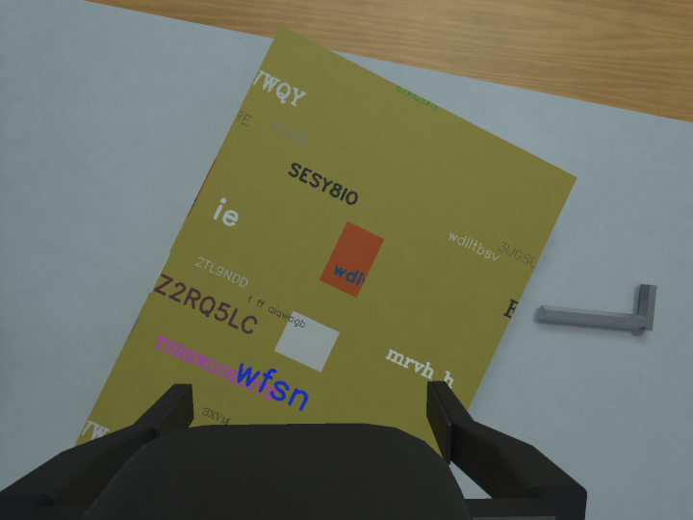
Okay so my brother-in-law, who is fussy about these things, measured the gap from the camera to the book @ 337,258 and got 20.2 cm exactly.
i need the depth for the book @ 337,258 It's 20.2 cm away.
